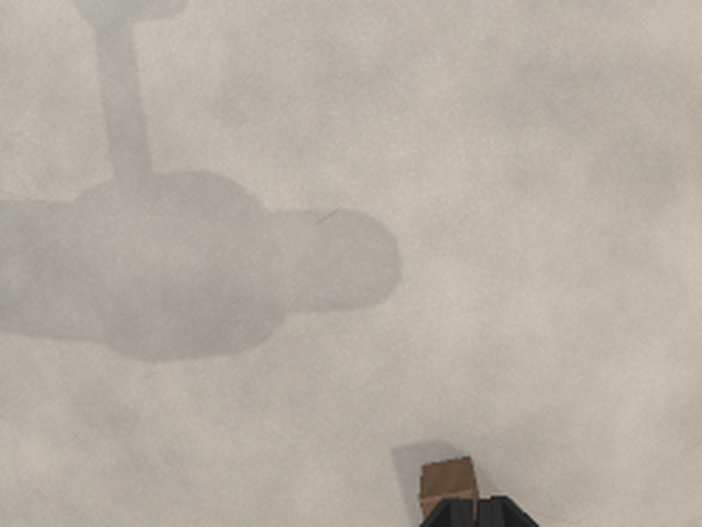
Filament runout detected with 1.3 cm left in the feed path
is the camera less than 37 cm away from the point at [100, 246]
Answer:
yes
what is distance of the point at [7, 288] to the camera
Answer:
~27 cm
